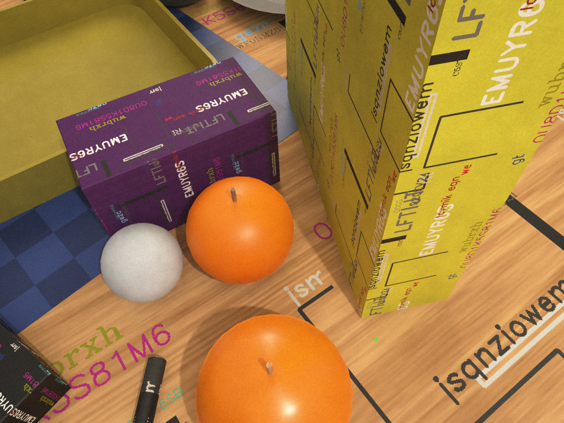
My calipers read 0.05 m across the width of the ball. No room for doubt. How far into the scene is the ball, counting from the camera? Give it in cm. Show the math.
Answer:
Physical size ≈ 5.0 cm (from the question)
Endpoints: (100, 262), (183, 262)
Size in the image = 183 - 100 = 83 px
Focal length ≈ 470 px
Depth = focal length · physical size / size in the image = 470 · 5.0 / 83 = 28.3 cm
